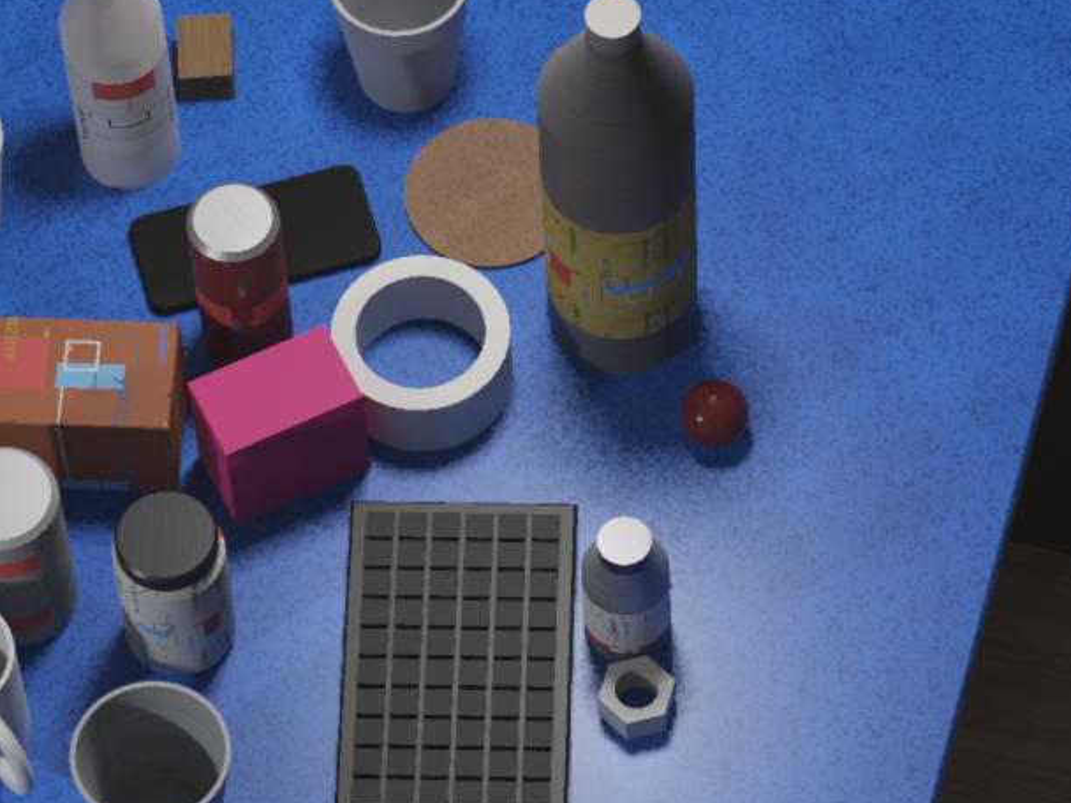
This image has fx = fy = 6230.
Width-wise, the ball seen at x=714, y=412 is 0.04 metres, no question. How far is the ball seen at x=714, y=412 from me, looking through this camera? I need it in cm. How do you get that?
Real span ≈ 4.0 cm (from the question)
Edges: (680, 412), (747, 412)
Span in the image = 747 - 680 = 67 px
Depth = focal length · real span / span in the image = 6230 · 4.0 / 67 = 371.9 cm
